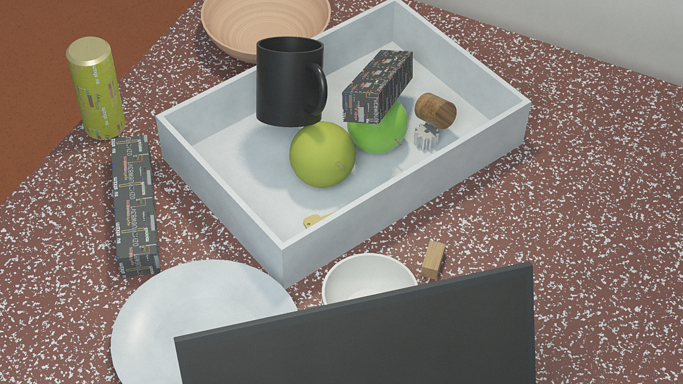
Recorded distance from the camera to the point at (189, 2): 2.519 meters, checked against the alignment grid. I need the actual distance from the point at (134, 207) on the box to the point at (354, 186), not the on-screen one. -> roughly 0.239 meters
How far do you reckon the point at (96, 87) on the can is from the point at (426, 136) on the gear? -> roughly 0.367 meters
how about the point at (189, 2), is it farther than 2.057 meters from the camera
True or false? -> true
